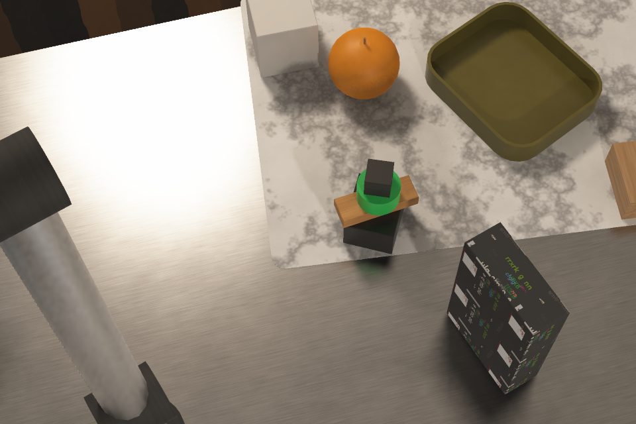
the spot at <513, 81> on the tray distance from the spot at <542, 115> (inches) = 2.2
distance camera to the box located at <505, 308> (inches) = 36.1
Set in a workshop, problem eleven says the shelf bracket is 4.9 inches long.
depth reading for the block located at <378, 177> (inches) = 40.4
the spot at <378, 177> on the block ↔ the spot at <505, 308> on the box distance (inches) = 7.5
